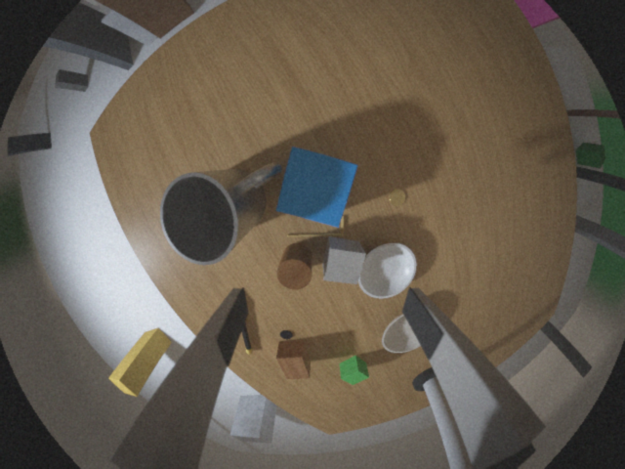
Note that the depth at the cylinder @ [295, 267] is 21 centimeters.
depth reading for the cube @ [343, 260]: 22 centimeters
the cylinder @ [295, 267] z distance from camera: 21 centimeters
